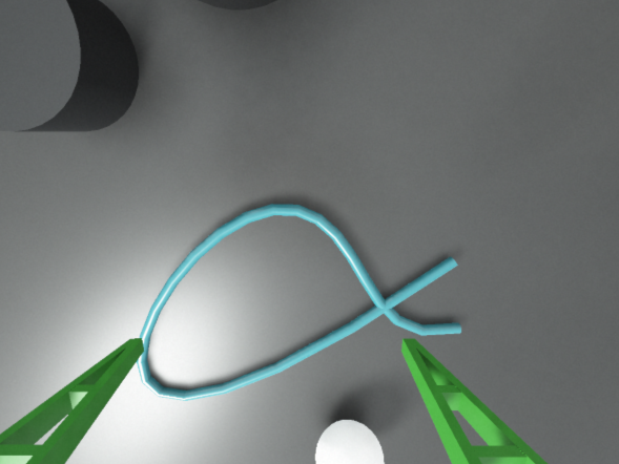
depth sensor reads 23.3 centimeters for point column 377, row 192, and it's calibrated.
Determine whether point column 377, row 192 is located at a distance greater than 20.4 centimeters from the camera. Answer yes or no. Yes.
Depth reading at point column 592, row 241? 25.3 centimeters.
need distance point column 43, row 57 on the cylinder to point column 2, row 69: 2 centimeters.
